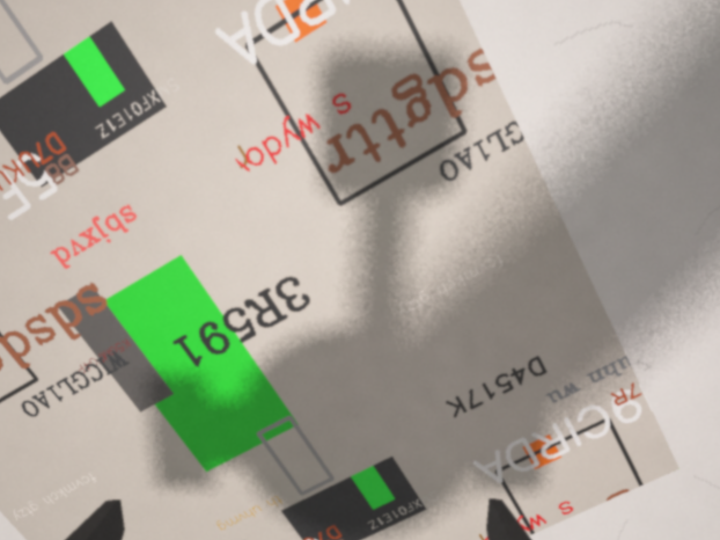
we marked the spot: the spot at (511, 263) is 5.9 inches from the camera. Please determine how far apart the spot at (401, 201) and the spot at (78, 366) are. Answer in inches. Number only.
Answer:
4.5
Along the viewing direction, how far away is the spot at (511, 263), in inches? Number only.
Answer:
5.9
